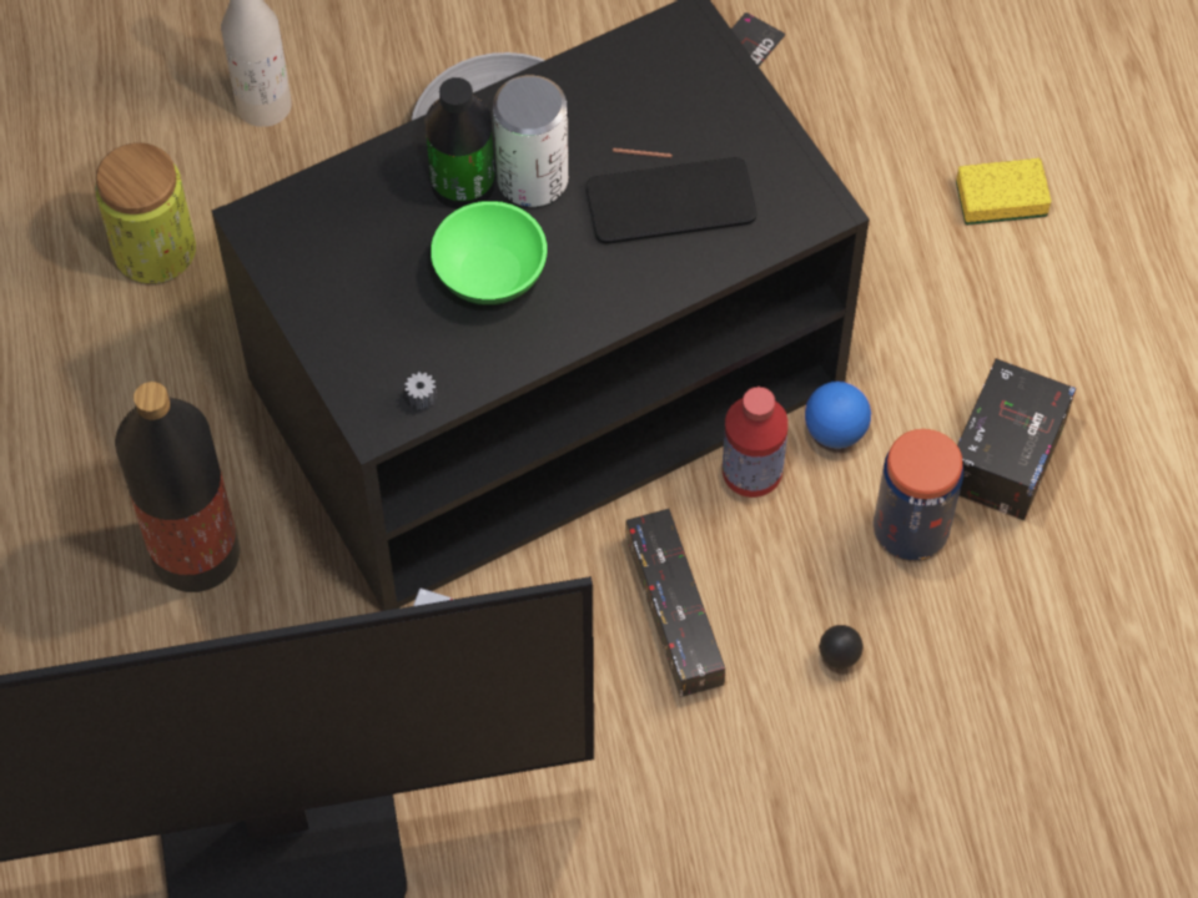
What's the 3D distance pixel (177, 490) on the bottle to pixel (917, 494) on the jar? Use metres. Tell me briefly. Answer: I get 0.69 m.
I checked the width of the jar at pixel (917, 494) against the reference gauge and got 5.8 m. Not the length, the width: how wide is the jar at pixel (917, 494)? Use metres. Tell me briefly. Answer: It looks closer to 0.07 m, so I'd double-check that 5.8 m.
